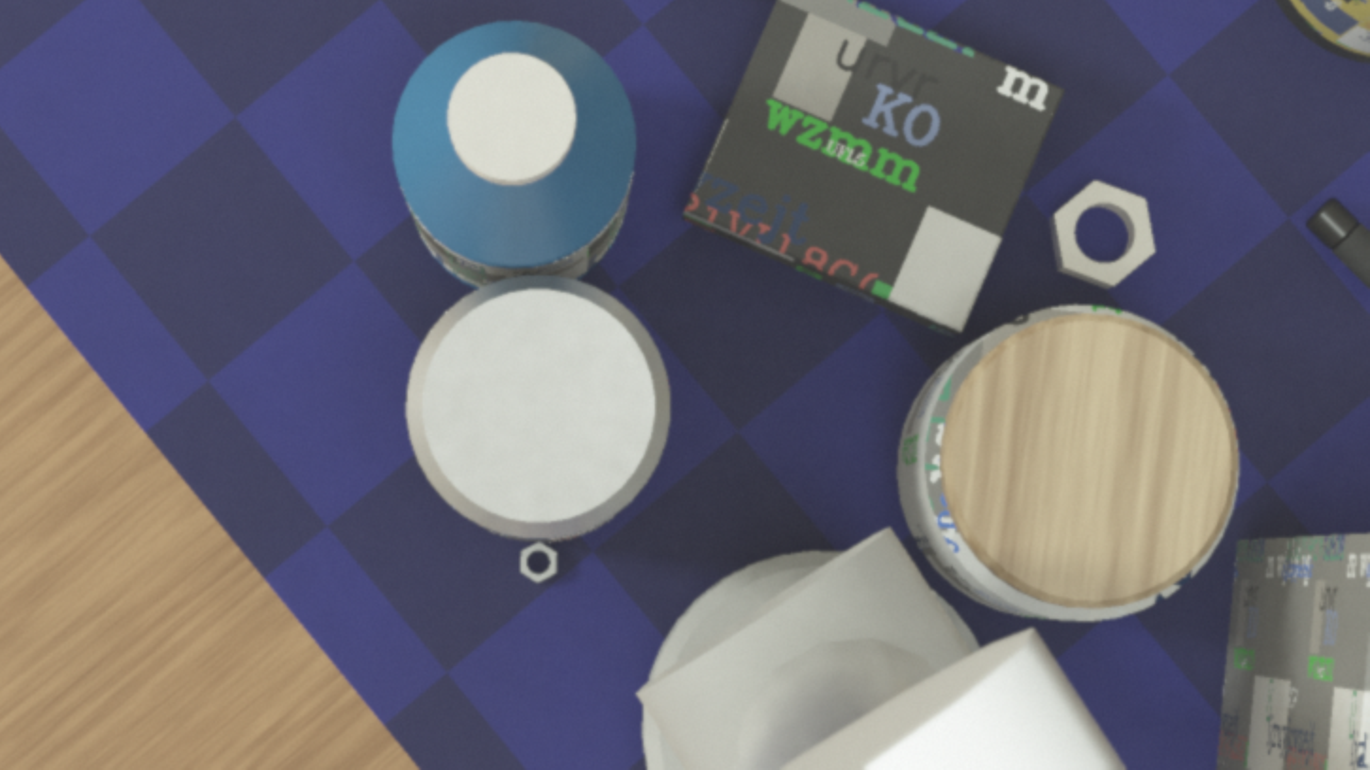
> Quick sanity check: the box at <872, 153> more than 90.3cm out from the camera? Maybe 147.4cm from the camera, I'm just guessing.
yep
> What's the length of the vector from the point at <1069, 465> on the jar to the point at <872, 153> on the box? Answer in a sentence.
Measured point to point, the point at <1069, 465> on the jar and the point at <872, 153> on the box are 12.7cm apart.
